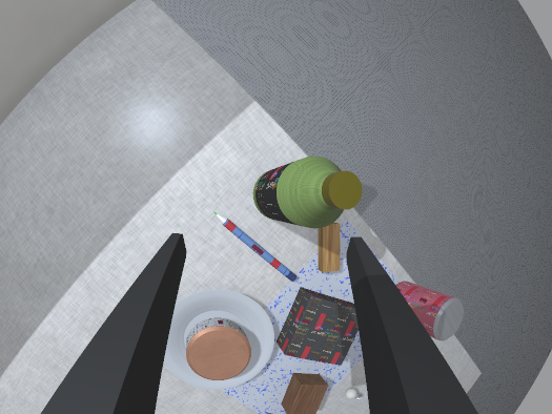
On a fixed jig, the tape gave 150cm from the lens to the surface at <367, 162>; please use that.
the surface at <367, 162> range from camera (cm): 150
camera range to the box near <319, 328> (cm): 37.9
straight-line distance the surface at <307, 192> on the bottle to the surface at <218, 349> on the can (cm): 23.8
